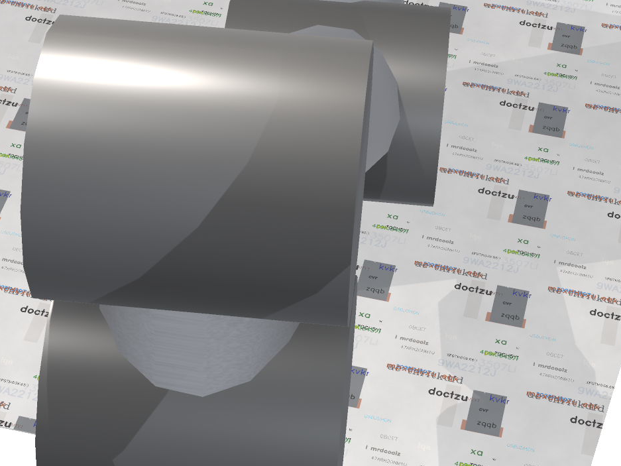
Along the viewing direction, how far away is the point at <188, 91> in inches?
~25 inches
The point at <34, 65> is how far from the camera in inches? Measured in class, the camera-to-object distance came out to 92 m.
92 m can't be right. It looks like about 92.1 inches.
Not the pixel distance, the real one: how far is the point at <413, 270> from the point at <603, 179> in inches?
~10.6 inches
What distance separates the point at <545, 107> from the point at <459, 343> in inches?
~15.2 inches
